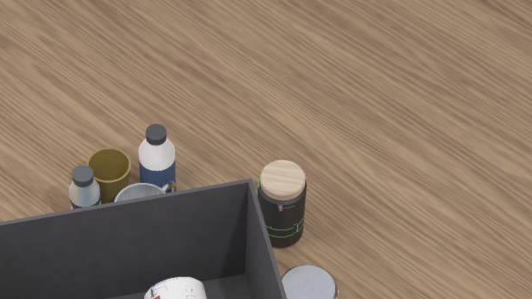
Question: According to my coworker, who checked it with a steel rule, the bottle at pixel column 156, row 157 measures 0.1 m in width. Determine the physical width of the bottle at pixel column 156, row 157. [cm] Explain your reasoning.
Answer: Real size ≈ 10.0 cm (as stated)
No estimate is needed, so the answer is 10.0 cm.
